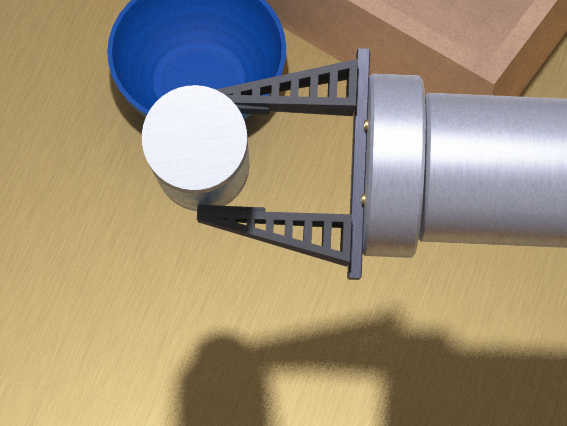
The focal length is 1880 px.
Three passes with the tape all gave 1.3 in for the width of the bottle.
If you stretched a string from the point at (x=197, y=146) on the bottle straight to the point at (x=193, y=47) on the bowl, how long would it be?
Approximately 13.8 in.
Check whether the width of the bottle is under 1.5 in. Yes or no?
Yes.
